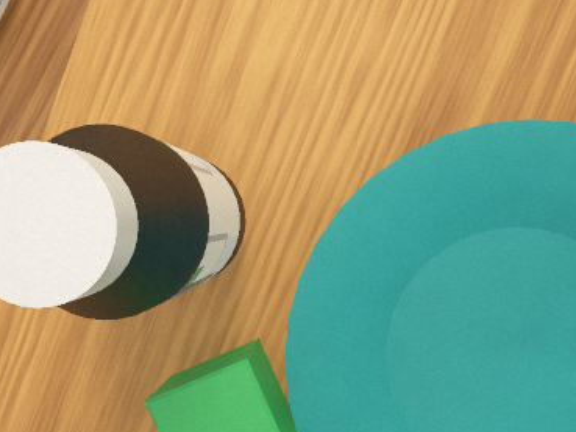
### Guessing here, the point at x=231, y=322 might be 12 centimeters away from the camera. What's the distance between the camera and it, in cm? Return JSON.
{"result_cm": 23}

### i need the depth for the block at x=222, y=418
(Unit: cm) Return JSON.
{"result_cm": 20}

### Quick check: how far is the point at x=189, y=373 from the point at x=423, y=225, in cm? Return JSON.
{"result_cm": 9}

